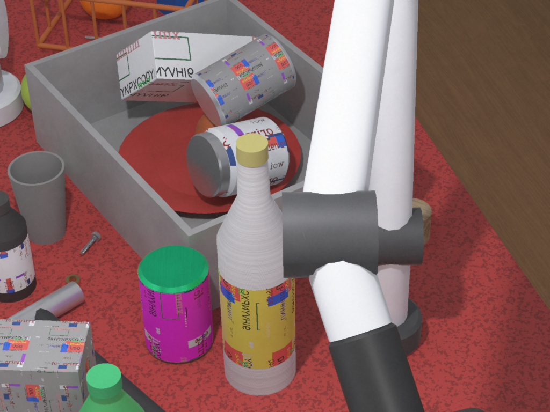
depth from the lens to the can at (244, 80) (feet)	5.3
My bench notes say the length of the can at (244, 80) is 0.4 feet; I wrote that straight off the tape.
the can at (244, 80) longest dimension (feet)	0.4
